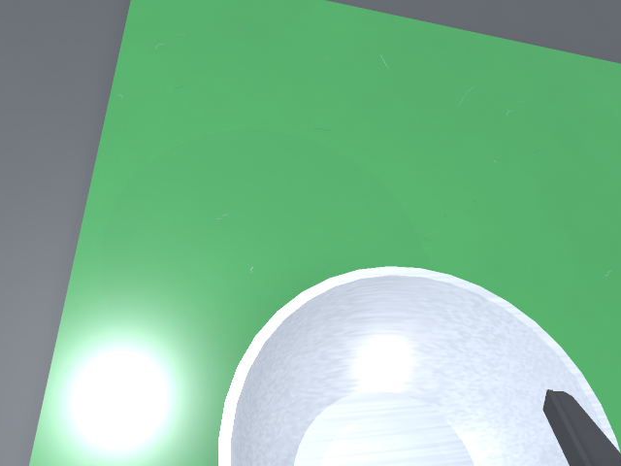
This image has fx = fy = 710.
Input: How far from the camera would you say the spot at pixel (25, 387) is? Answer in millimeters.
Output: 210 millimetres
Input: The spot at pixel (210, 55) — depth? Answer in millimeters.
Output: 294 millimetres
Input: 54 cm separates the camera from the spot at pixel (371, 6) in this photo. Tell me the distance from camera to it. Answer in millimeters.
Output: 540 millimetres
